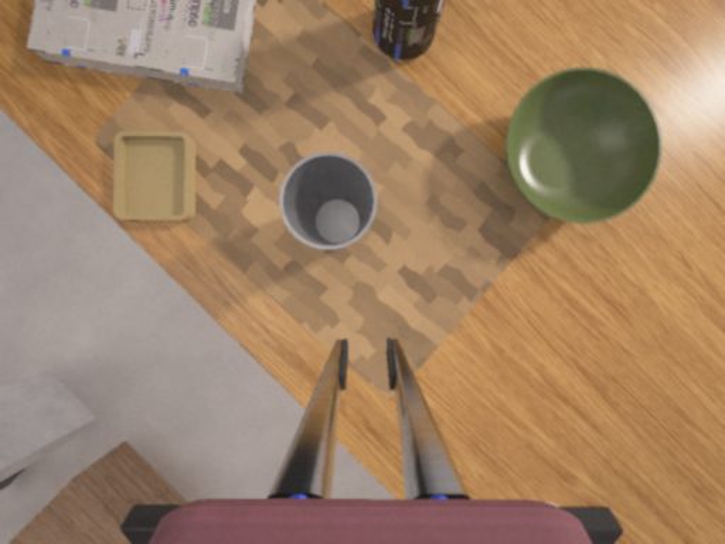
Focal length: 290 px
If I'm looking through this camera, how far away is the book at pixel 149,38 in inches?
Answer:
The camera is 12.9 in from the book at pixel 149,38.
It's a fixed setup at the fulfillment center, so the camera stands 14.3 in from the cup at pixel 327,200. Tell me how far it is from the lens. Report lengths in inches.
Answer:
I'll go with the given 14.3 in.
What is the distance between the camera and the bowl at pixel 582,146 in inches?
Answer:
It's 14.6 in away.
